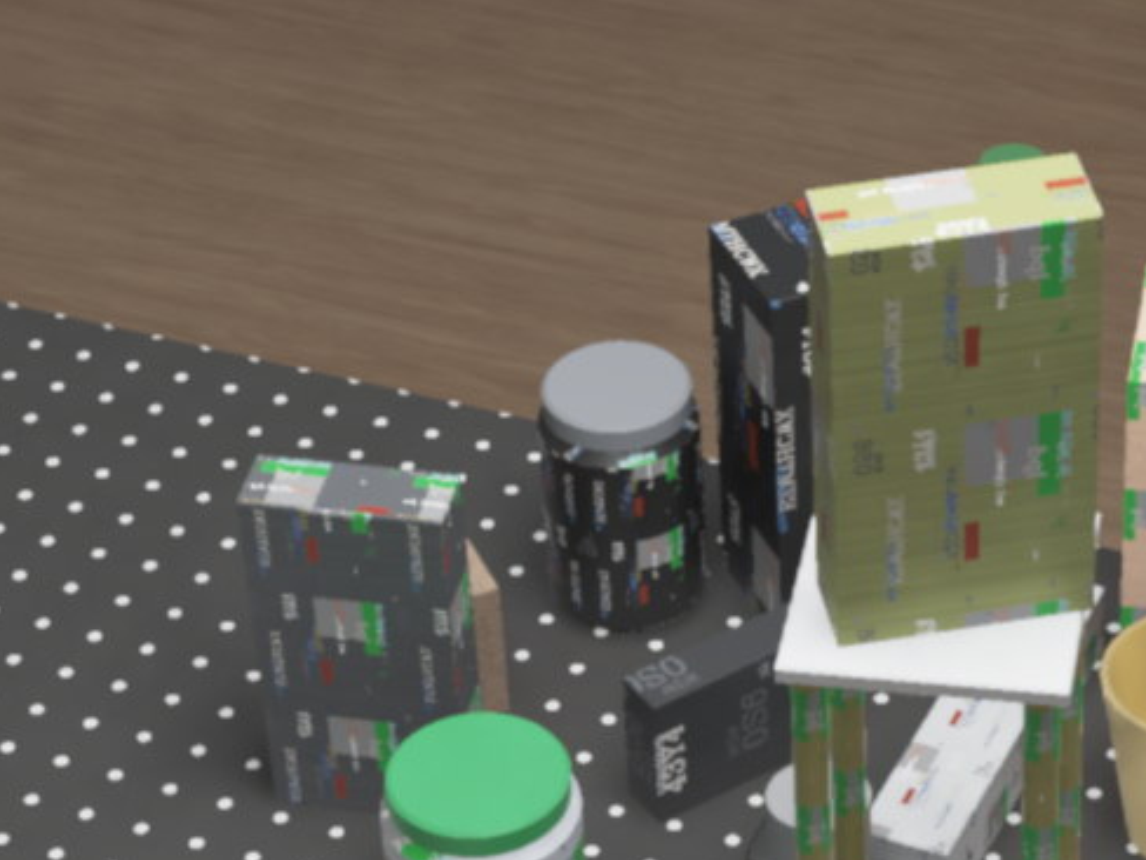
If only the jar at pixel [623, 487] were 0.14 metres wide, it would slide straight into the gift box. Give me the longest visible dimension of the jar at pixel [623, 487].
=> 0.14 metres.
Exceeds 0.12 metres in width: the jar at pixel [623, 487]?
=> No.
